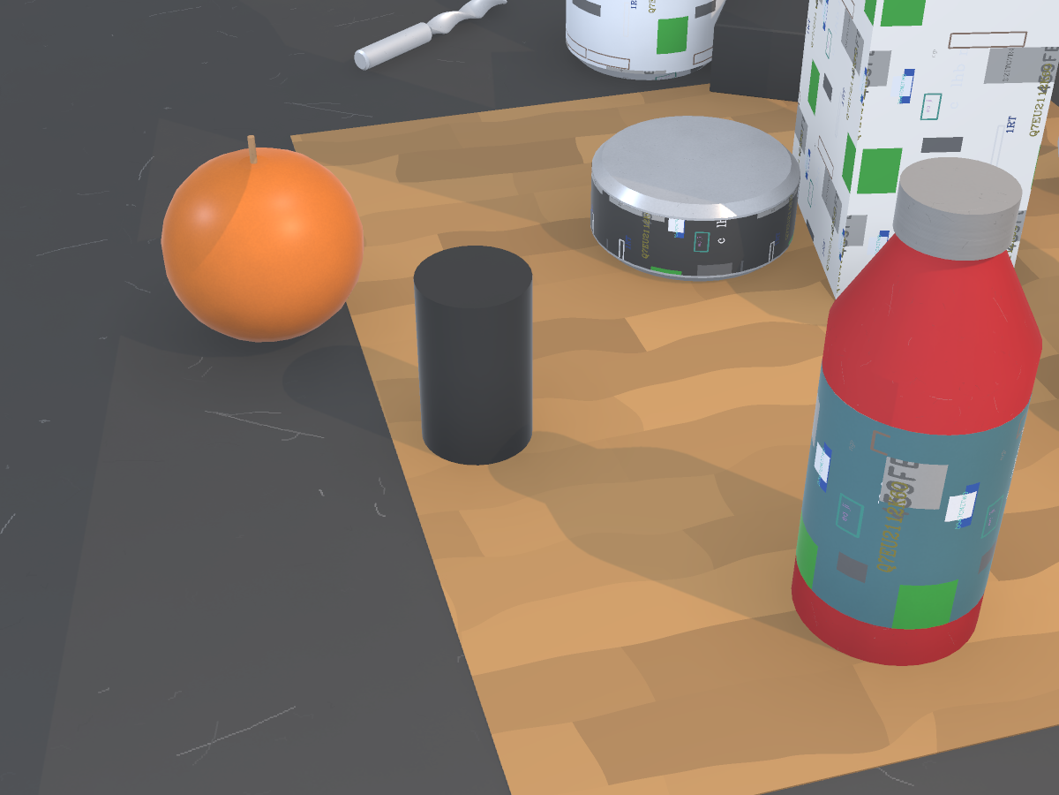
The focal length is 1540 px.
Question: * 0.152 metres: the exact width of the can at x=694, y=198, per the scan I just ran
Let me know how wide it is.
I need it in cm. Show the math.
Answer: Physical span ≈ 15.2 cm (as stated)
So the width is 15.2 cm.
